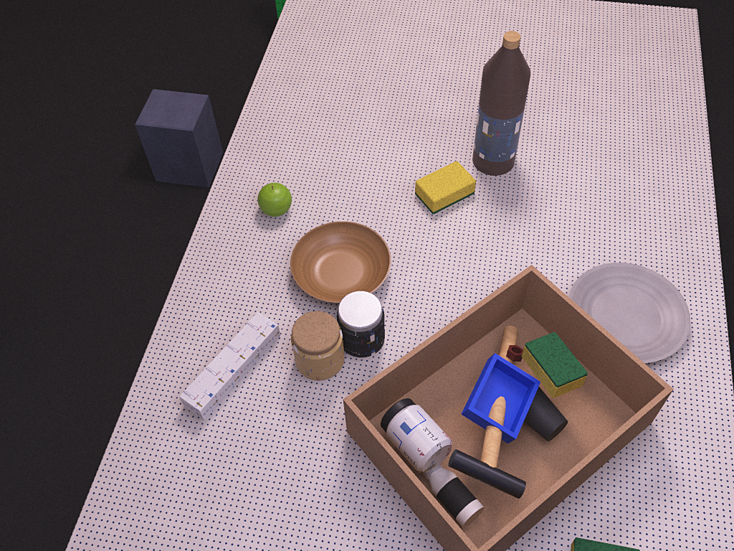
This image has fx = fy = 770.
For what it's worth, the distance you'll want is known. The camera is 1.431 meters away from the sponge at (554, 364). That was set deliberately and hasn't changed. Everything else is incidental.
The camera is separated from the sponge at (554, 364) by 1.431 meters.
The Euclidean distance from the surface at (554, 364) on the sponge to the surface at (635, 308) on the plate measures 0.343 meters.
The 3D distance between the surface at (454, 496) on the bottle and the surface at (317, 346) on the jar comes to 0.38 meters.
